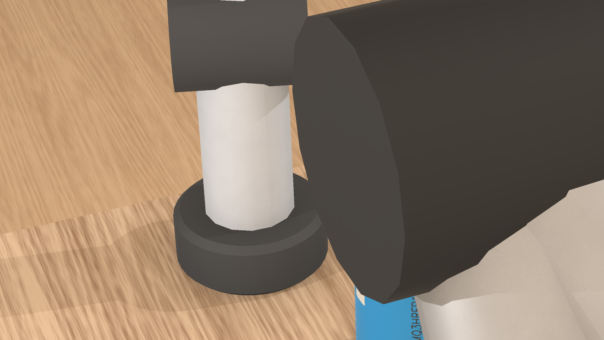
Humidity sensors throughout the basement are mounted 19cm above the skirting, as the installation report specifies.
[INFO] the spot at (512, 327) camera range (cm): 63
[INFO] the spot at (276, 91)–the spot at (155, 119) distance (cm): 150
